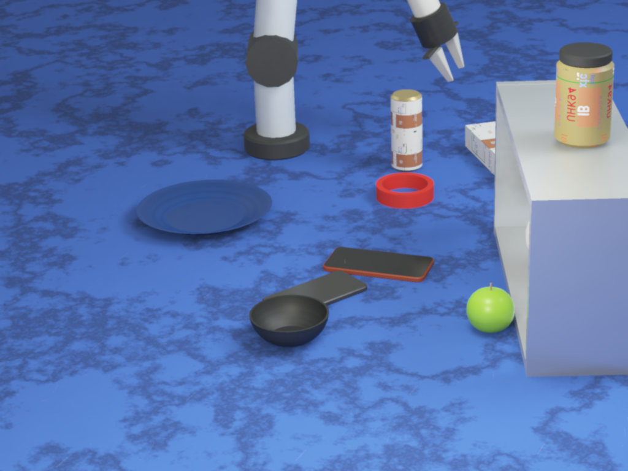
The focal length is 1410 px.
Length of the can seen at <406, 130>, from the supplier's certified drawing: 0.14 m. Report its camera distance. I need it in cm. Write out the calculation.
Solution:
Actual size = 14.0 cm, as given
Endpoints: (406, 89), (407, 171)
Size in pixels = √((407 − 406)² + (171 − 89)²) = 82 px
Distance from the camera = focal length × actual size ÷ size in pixels = 1410 × 14.0 ÷ 82 = 240.7 cm
